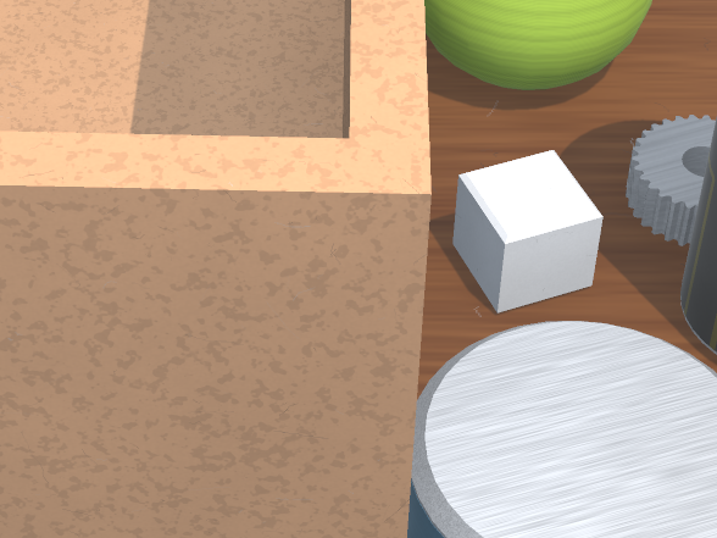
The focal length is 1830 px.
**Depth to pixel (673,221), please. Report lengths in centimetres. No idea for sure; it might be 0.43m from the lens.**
52.2 centimetres

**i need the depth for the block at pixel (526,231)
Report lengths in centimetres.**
48.7 centimetres

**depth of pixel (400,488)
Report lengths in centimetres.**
34 centimetres

